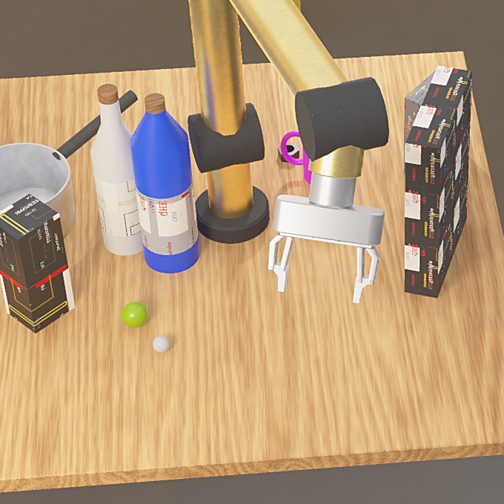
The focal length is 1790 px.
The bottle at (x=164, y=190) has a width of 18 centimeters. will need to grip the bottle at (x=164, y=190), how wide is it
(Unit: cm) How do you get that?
Physical size = 18.0 cm, as given
Answer: 18.0 cm
